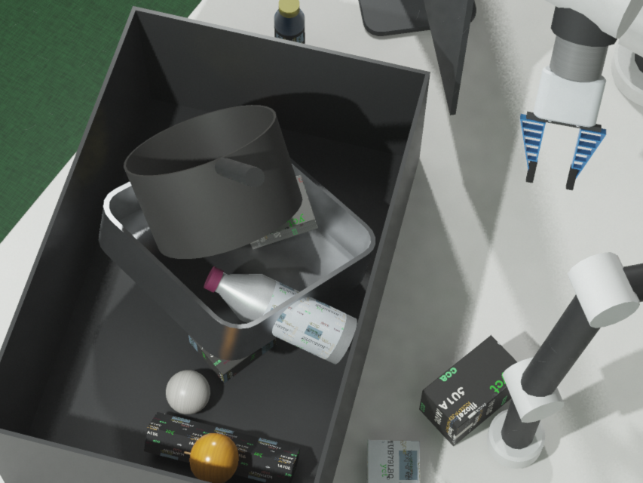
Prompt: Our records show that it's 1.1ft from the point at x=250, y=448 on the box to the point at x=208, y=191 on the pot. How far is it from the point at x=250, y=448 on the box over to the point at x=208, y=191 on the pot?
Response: 1.1ft

